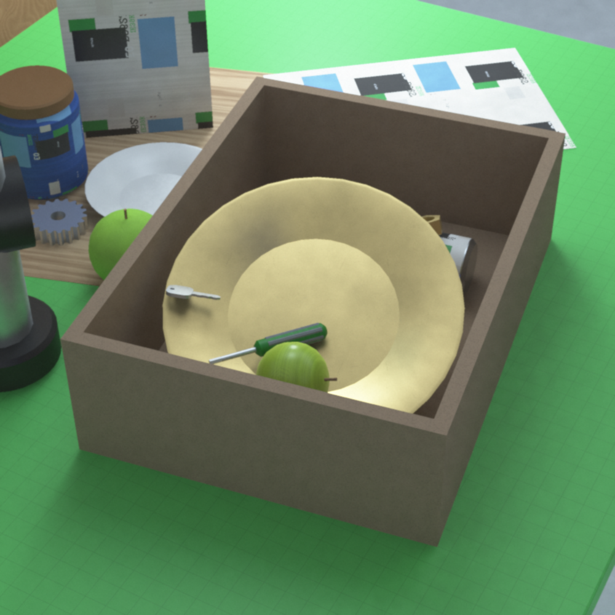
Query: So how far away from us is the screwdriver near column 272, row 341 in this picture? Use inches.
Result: About 42.5 inches.
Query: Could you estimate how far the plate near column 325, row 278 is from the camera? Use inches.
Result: The plate near column 325, row 278 sits about 44.4 inches away.
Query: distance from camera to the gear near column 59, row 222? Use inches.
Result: Its depth is about 51.2 inches.
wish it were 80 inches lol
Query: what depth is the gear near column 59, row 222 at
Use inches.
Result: Depth: 51.2 inches.
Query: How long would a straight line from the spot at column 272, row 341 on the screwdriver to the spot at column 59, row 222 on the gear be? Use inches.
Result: Just about 12.7 inches.
